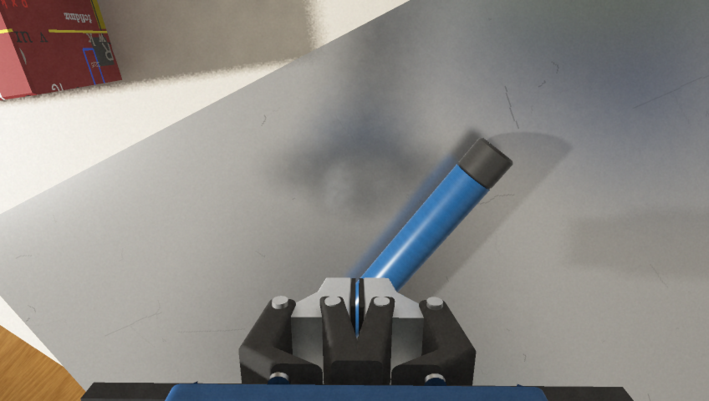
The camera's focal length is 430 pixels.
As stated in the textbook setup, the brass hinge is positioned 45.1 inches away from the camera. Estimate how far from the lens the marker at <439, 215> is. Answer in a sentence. The camera sees the marker at <439, 215> at a depth of 6.8 inches.
